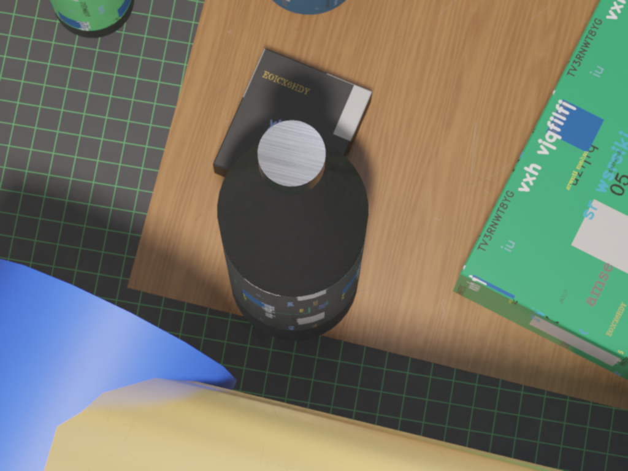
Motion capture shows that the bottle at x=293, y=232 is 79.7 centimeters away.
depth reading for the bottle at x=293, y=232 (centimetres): 79.7
